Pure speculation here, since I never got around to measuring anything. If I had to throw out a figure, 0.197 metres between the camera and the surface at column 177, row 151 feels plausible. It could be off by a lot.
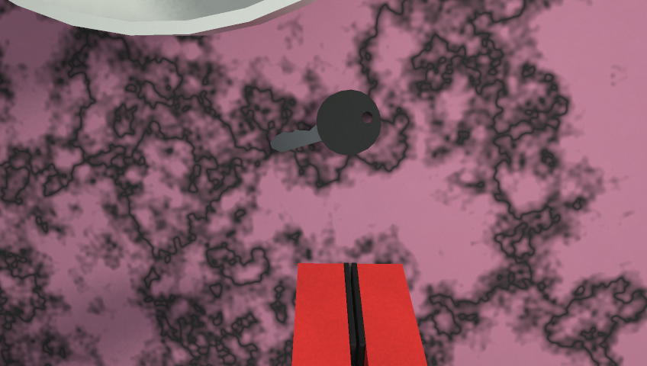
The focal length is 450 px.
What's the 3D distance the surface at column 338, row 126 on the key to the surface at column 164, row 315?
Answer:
0.103 metres
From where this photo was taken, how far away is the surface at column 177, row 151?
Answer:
0.171 metres
